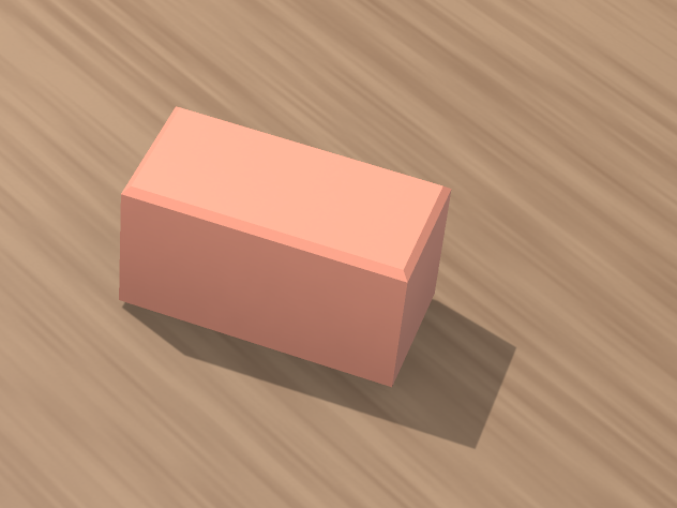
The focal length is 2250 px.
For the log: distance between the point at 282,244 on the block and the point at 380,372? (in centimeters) 3
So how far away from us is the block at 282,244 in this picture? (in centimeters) 41
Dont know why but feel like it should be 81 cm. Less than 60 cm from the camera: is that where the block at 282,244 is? yes
